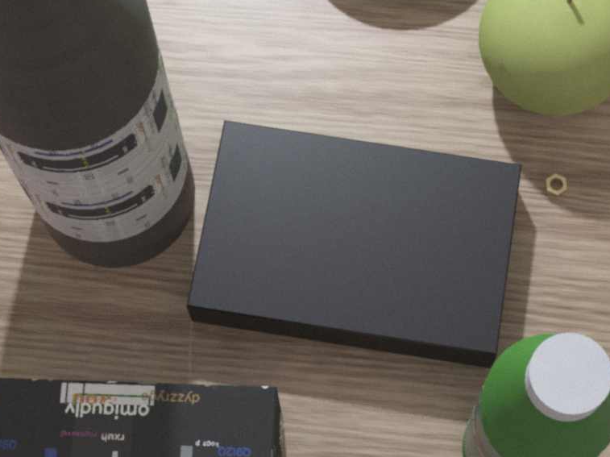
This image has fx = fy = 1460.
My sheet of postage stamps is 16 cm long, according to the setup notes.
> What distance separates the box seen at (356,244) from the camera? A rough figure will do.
Roughly 68 cm from the viewpoint.
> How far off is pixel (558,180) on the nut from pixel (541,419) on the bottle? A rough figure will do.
My estimate is 20 cm.
